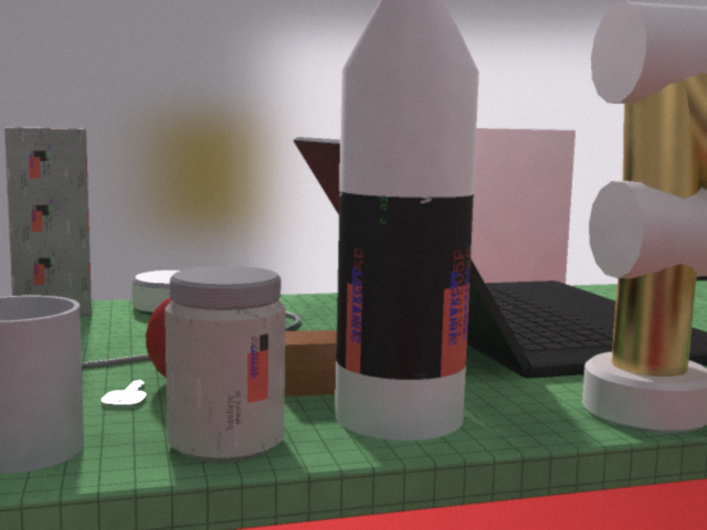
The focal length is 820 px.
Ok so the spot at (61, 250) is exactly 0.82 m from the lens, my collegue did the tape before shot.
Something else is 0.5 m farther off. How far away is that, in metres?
1.32 m
